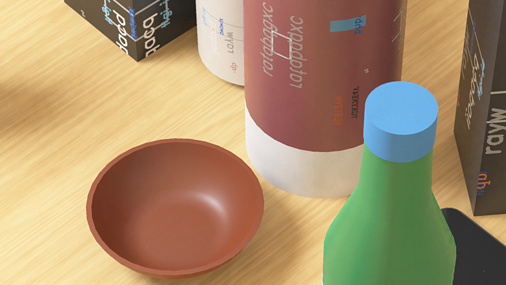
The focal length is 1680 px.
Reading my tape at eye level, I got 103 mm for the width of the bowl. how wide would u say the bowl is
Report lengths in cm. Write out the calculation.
Physical span ≈ 10.3 cm (from the question)
Answer: 10.3 cm
